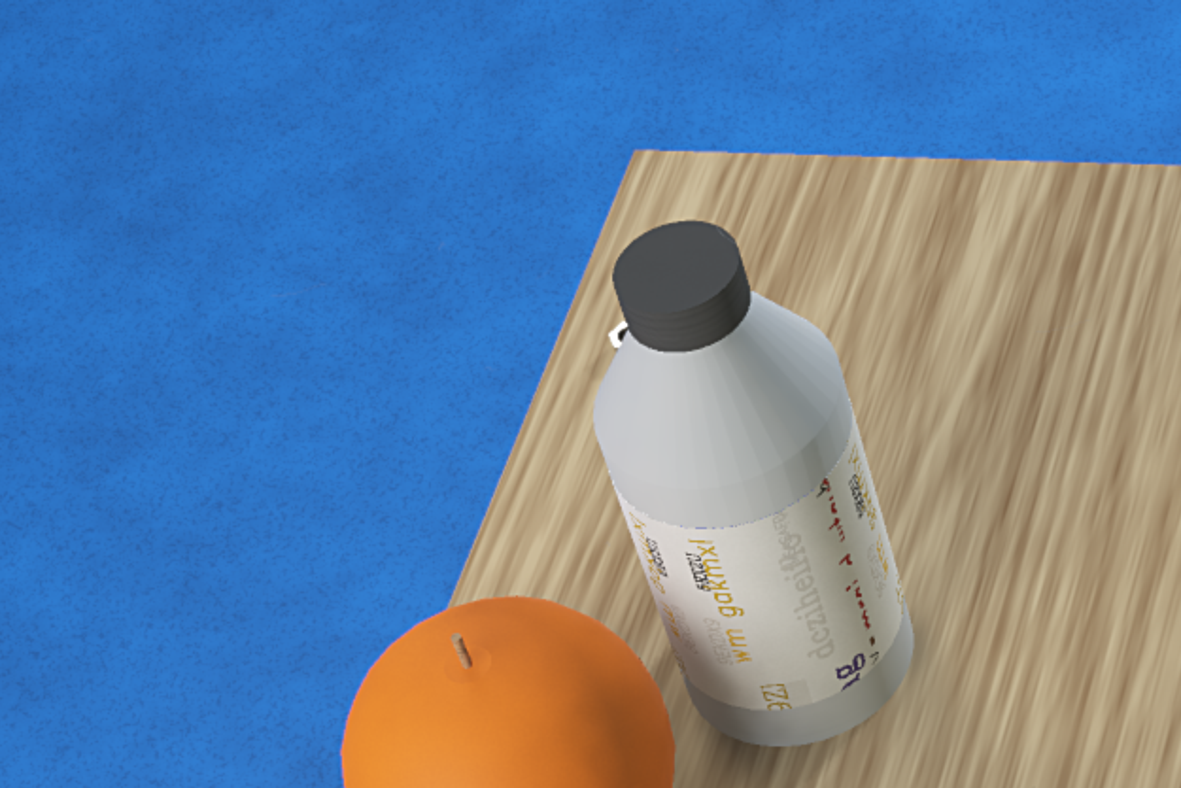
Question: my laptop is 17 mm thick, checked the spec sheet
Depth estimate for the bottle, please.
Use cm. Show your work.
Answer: Physical size ≈ 5.9 cm
Endpoints: (625, 515), (861, 448)
Size in the image = √((861 − 625)² + (515 − 448)²) = 245 px
Focal length ≈ 3590 px
Distance from the camera = focal length × physical size / size in the image = 3590 × 5.9 / 245 = 86.5 cm
